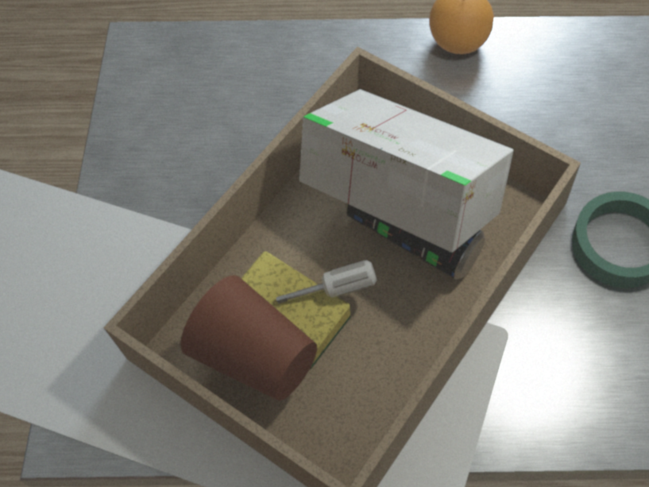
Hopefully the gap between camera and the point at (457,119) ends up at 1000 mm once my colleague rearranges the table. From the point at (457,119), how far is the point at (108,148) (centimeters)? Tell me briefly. My estimate is 37.5 centimetres.
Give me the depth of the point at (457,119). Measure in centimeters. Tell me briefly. 85 centimetres from the camera.
